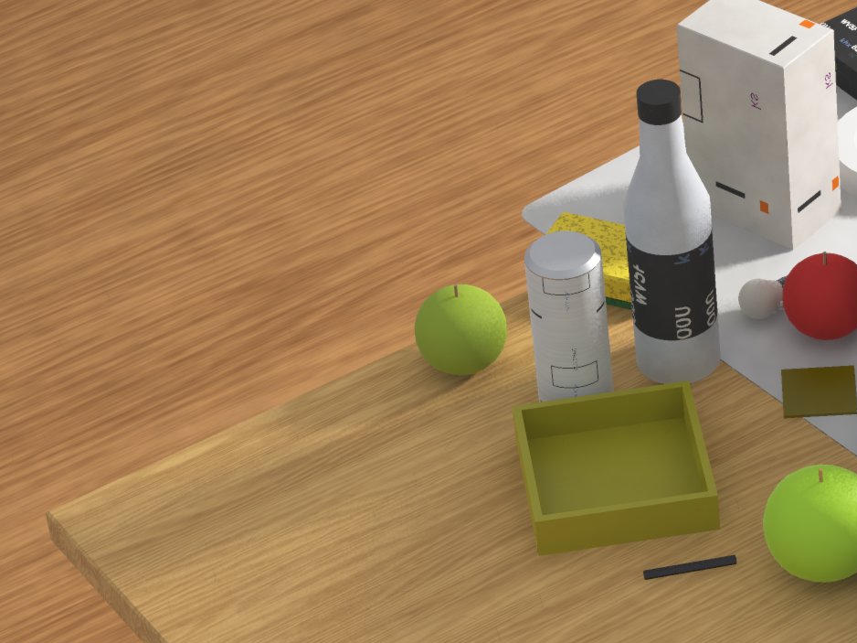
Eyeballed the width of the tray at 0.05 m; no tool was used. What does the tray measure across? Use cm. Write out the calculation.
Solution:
Depth ≈ 281.9 cm
Edges: (524, 481), (706, 454)
Size in the image = √((706 − 524)² + (481 − 454)²) = 184 px
Focal length ≈ 4150 px
Real size = depth × size in the image / focal length = 281.9 × 184 / 4150 = 12.5 cm
